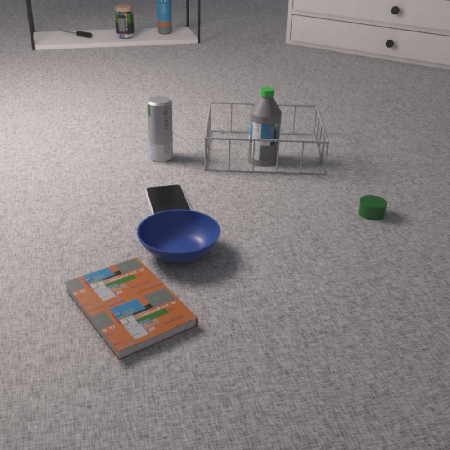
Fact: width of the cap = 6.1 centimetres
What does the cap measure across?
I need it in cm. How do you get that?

Real size = 6.1 cm (your figure)
So the width is 6.1 cm.
